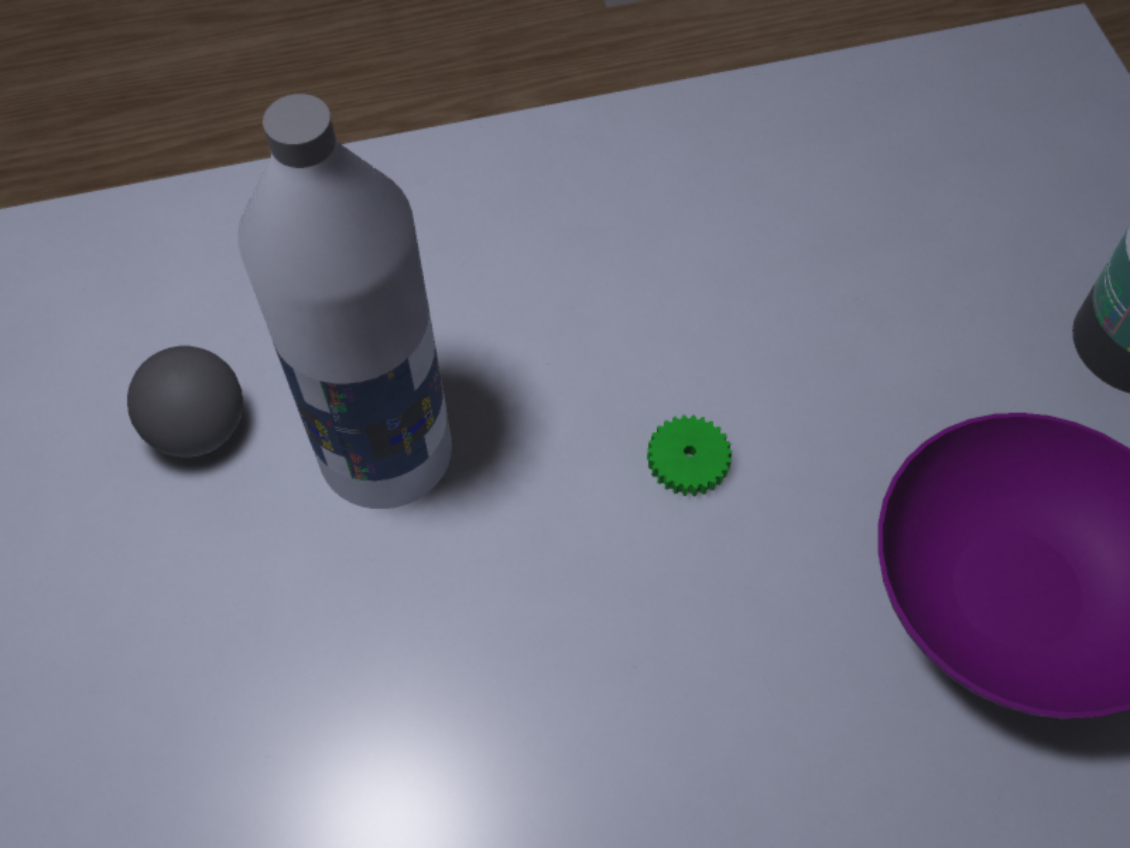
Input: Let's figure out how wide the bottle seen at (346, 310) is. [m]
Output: 0.08 m.
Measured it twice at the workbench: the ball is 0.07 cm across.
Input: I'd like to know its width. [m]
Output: 0.07 cm can't be right. It looks like about 0.07 m.
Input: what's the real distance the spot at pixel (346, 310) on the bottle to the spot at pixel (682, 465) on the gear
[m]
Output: 0.28 m.
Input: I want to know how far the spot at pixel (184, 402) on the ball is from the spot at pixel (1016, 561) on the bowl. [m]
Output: 0.52 m.
